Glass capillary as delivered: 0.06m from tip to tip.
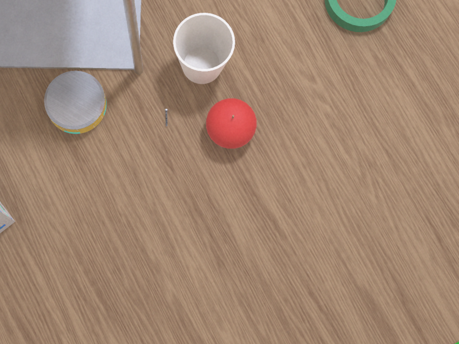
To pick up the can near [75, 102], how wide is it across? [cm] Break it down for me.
Depth ≈ 115.3 cm
Edge pixels: (47, 114), (103, 90)
Size in pixels = √((103 - 47)² + (114 - 90)²) = 61 px
Focal length ≈ 830 px
Real size = depth · size in pixels / focal length = 115.3 · 61 / 830 = 8.5 cm
